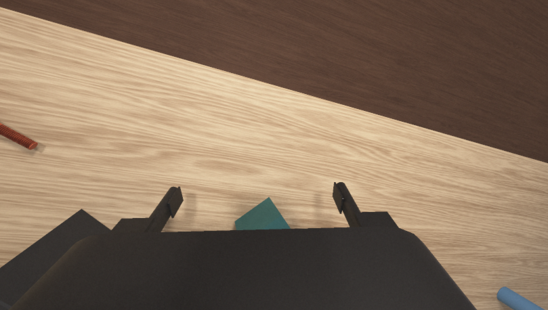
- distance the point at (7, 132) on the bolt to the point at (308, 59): 93 centimeters
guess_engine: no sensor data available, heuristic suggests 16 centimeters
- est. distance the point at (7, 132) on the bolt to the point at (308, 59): 93 centimeters
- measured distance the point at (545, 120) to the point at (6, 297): 225.6 centimeters
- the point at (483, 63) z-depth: 117.8 centimeters
